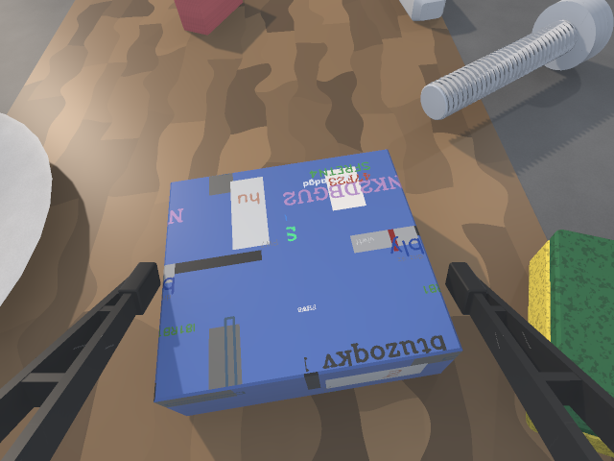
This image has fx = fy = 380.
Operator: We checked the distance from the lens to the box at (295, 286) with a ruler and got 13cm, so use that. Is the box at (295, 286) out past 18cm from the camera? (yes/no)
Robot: No
